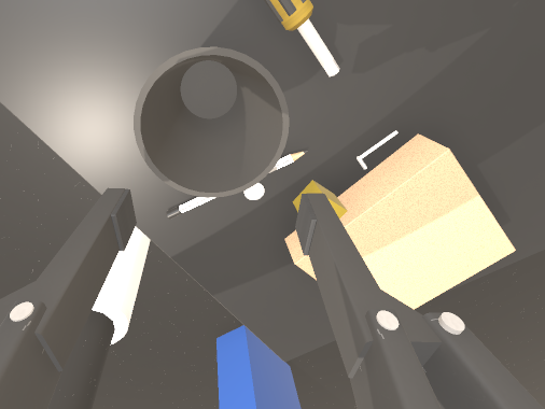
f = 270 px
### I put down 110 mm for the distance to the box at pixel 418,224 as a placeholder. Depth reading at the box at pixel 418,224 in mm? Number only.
285

